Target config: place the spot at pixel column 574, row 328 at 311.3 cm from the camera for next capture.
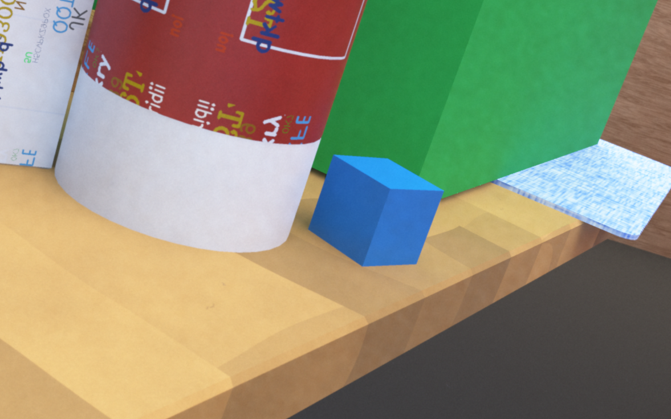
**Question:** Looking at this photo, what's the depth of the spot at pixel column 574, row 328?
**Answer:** 309.6 cm

